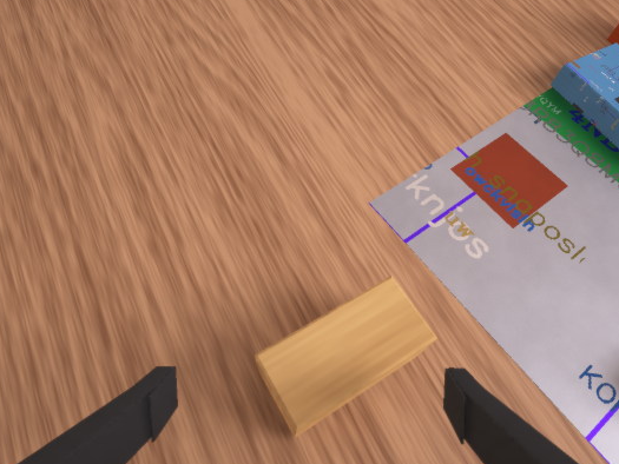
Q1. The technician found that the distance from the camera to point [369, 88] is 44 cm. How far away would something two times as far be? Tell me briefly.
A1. It works out to 88 cm.

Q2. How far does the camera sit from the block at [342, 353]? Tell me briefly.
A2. That's 24.9 cm.

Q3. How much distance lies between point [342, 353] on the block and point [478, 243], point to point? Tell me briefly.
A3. I get 17.5 cm.

